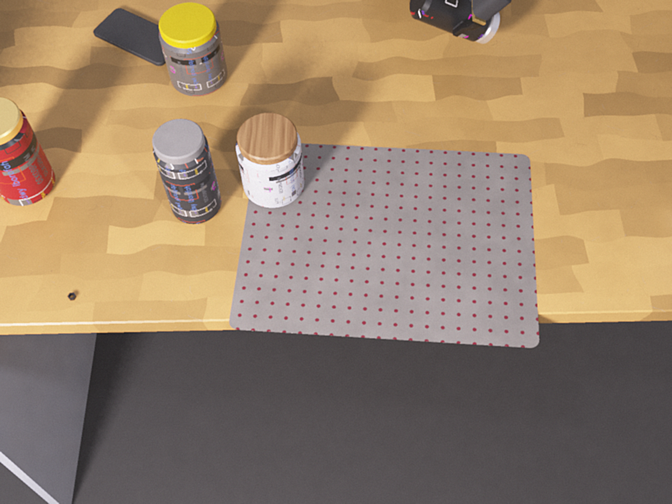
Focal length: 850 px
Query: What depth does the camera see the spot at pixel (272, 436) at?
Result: Approximately 196.4 cm
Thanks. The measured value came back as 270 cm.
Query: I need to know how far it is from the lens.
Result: 270 cm
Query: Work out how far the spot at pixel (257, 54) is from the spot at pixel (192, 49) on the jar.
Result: Approximately 21.3 cm
